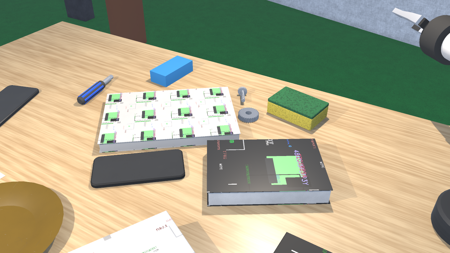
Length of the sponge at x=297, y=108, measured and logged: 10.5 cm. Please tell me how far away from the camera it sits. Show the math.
Physical size ≈ 10.5 cm (as stated)
Edges: (269, 97), (324, 118)
Size in pixels = √((324 - 269)² + (118 - 97)²) = 59 px
Focal length ≈ 410 px
Depth = focal length · physical size / size in pixels = 410 · 10.5 / 59 = 73.0 cm
